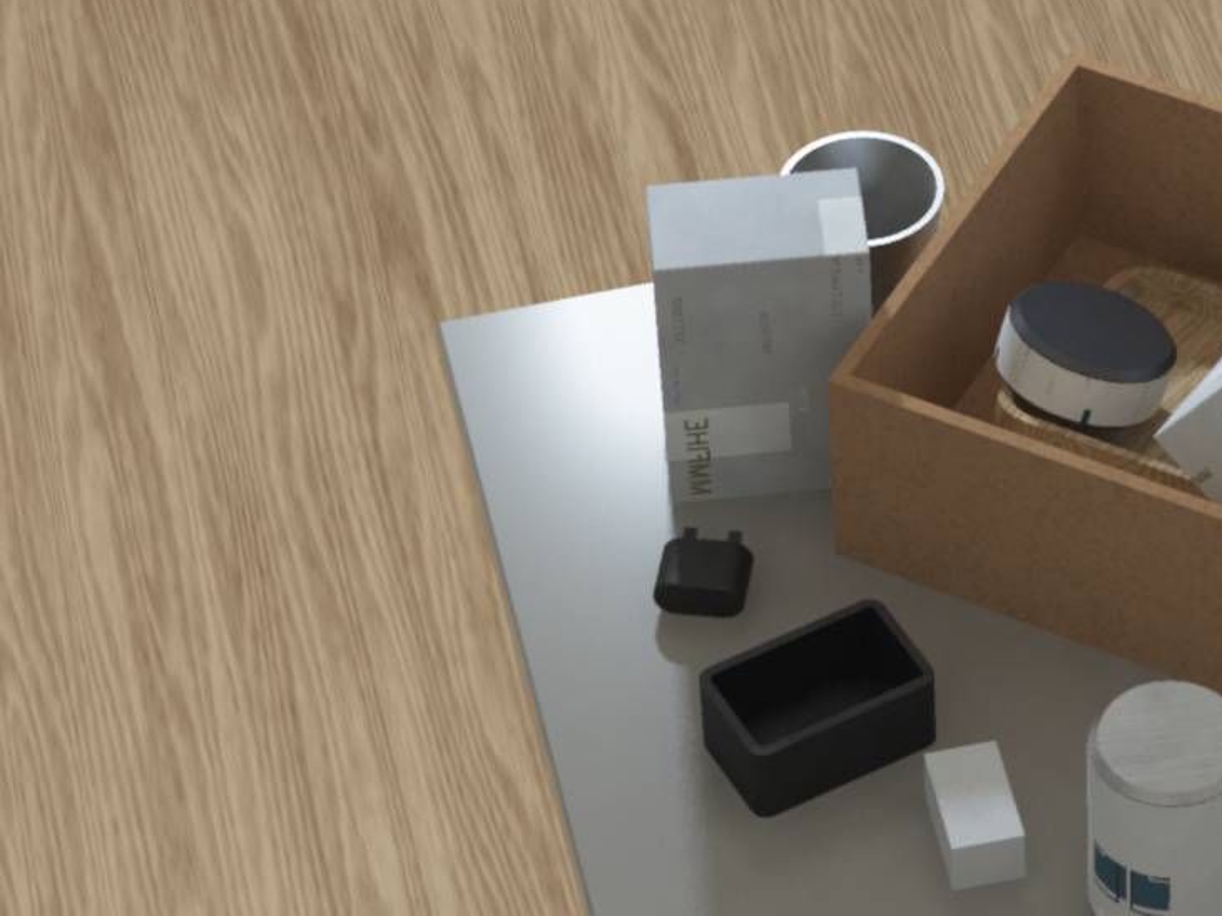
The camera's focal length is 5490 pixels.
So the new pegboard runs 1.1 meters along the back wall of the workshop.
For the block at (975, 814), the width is 0.04 meters.
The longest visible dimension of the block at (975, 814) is 0.06 meters.
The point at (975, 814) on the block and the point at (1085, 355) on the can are 0.24 meters apart.
